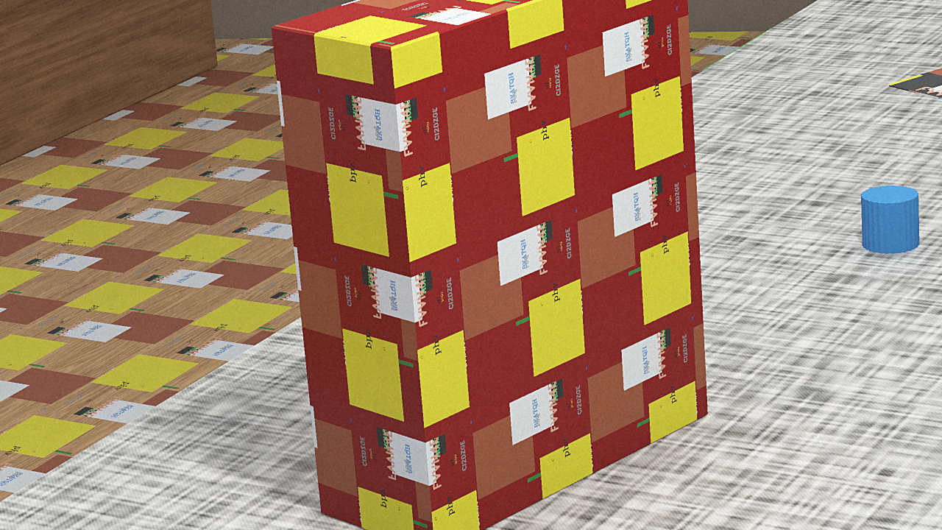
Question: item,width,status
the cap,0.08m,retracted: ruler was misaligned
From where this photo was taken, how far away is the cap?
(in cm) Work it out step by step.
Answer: Real size ≈ 2.7 cm
Edges: (862, 219), (918, 219)
Size in pixels = 918 - 862 = 56 px
Focal length ≈ 2650 px
Depth = focal length * real size / size in pixels = 2650 * 2.7 / 56 = 127.8 cm
